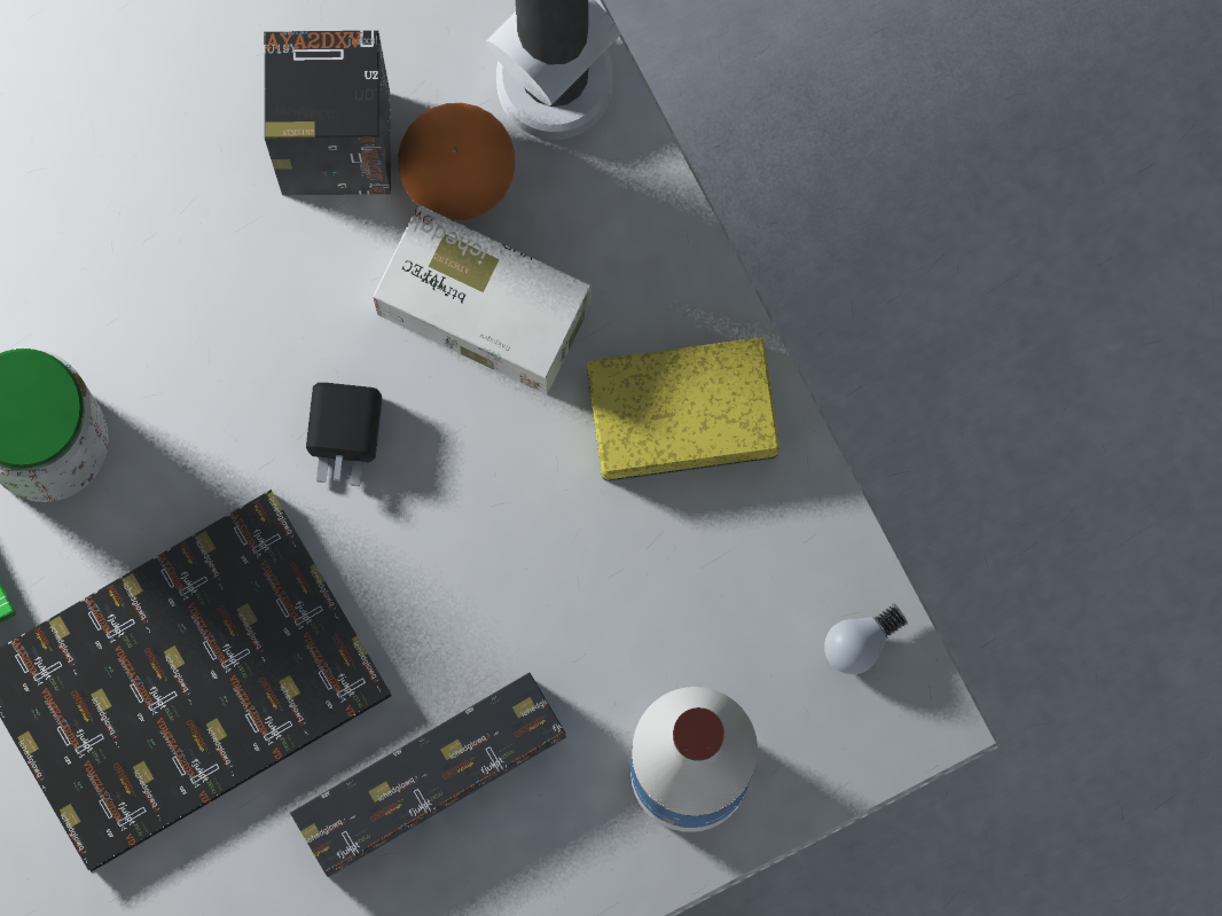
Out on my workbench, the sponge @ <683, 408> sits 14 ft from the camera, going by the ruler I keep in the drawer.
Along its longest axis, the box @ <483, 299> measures 0.5 ft.
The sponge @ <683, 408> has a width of 0.3 ft.
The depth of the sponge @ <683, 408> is 14 ft.
